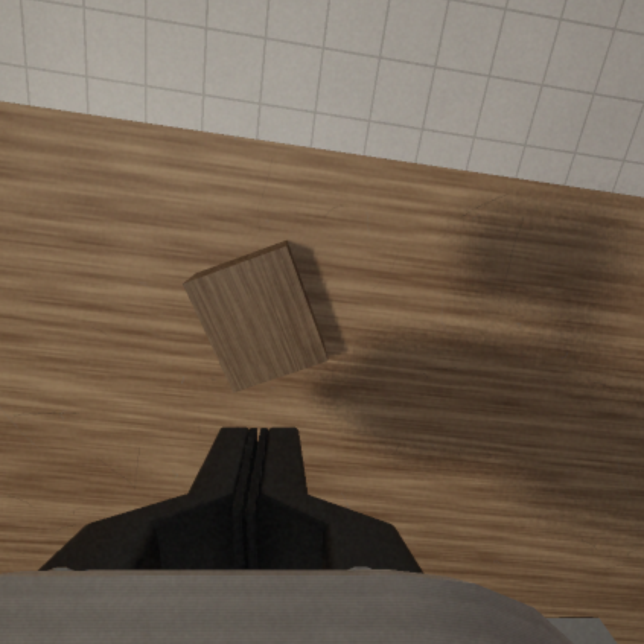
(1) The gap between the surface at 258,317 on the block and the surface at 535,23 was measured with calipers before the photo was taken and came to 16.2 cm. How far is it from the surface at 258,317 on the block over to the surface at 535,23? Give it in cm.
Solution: In the real scene, the surface at 258,317 on the block and the surface at 535,23 are separated by 16.2 cm, point to point.
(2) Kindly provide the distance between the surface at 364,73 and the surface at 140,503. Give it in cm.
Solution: Going straight from the surface at 364,73 to the surface at 140,503 covers 24.5 cm.
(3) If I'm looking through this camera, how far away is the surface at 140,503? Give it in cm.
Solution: Relative to the camera, the surface at 140,503 sits at a depth of 21.8 cm.
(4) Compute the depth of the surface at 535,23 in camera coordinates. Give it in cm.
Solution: In camera coordinates, the surface at 535,23 has a depth of 16.2 cm.
